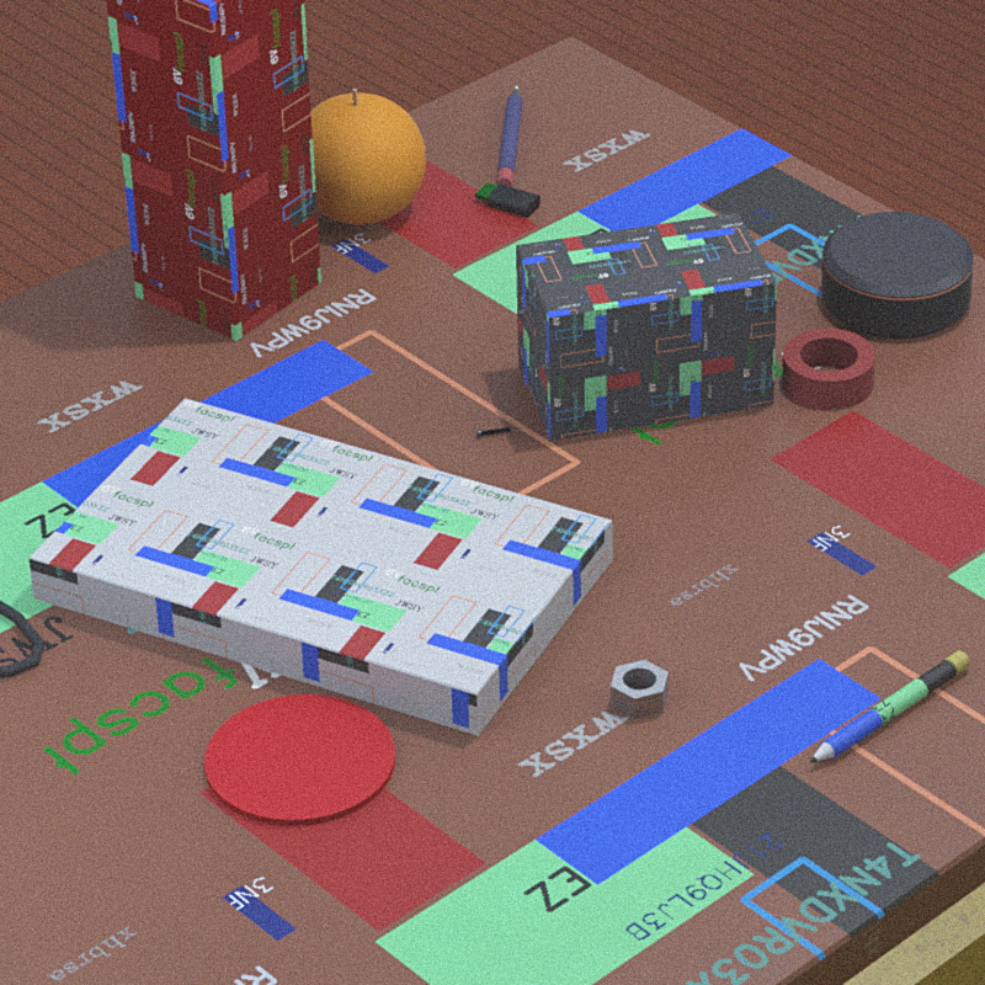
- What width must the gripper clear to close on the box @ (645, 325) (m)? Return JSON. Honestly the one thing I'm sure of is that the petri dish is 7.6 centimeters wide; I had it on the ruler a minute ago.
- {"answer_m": 0.14}
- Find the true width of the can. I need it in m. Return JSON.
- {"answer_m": 0.08}
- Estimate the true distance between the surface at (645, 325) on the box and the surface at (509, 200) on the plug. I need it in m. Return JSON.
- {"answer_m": 0.23}
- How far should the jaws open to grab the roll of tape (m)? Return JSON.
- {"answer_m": 0.05}
